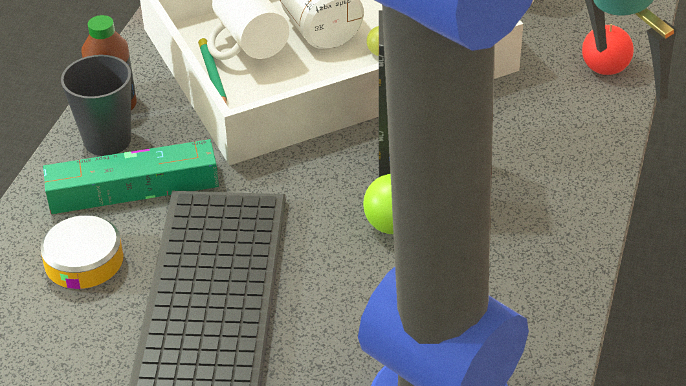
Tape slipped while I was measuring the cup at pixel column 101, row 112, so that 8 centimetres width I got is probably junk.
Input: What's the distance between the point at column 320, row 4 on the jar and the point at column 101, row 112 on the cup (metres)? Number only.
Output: 0.32
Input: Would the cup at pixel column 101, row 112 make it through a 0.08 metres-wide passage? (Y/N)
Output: Y
